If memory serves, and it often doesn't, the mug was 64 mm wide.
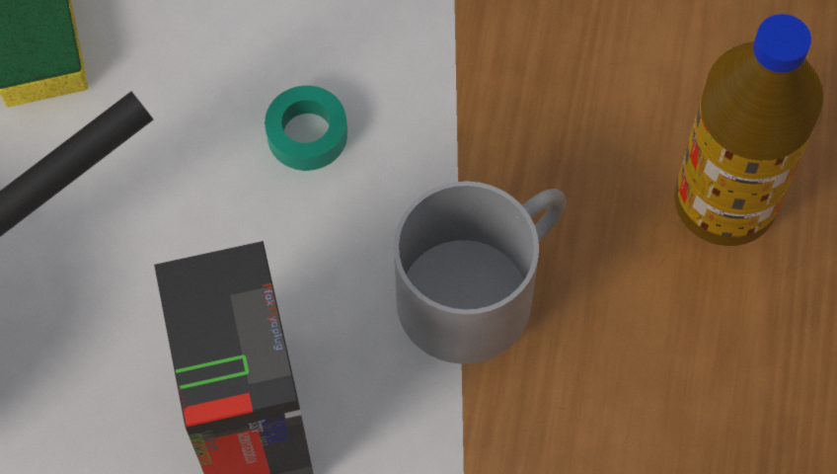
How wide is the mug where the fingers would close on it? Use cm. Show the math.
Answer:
Distance ~ 106.4 cm
Edges: (394, 240), (533, 286)
Size in pixels = sqrt((533 - 394)**2 + (286 - 240)**2) = 146 px
Focal length ~ 1770 px
Real size = distance * size in pixels / focal length = 106.4 * 146 / 1770 = 8.8 cm
